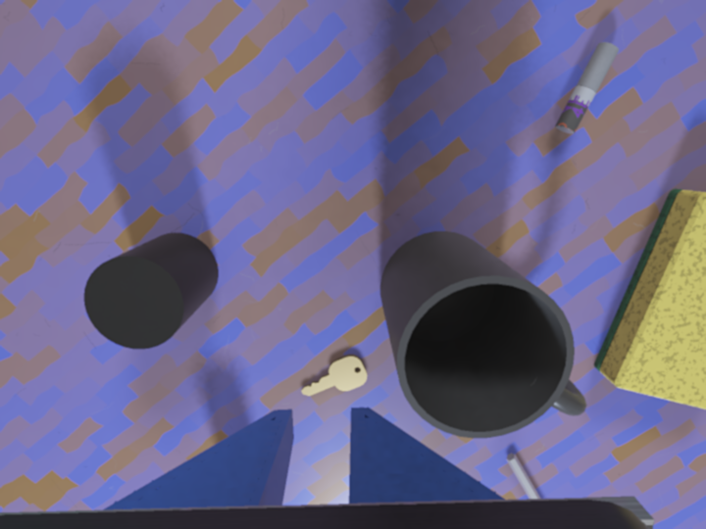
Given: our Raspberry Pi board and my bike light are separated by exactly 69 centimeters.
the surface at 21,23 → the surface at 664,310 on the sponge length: 36.5 centimeters
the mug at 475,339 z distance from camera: 25.5 centimeters
